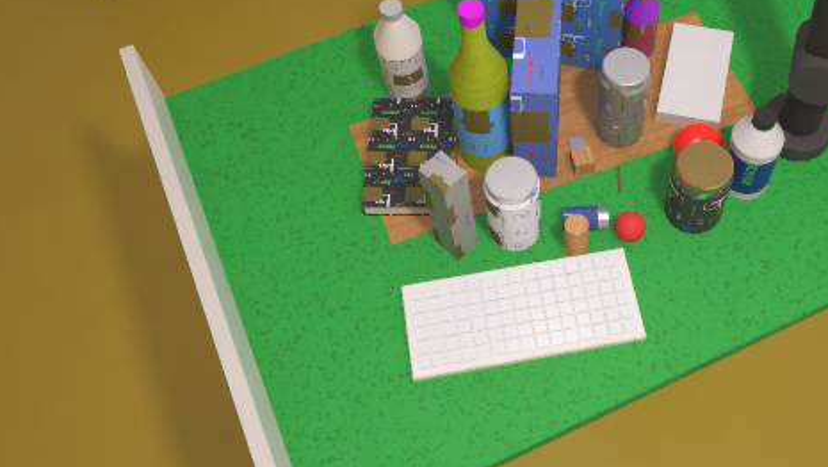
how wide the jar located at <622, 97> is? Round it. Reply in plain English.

I'd estimate 6 cm.

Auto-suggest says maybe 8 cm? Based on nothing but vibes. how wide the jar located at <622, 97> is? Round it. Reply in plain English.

Around 6 cm, I'd say.

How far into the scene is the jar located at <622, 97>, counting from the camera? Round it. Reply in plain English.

Roughly 122 cm.

